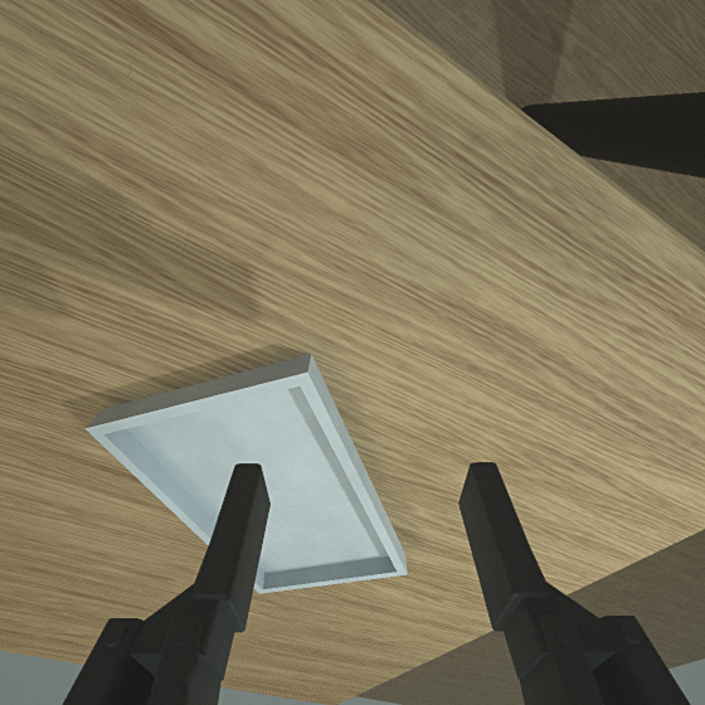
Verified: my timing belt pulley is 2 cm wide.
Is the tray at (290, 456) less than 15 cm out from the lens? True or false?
False.

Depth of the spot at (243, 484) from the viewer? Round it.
Around 11 cm.

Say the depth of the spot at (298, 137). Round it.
Around 13 cm.

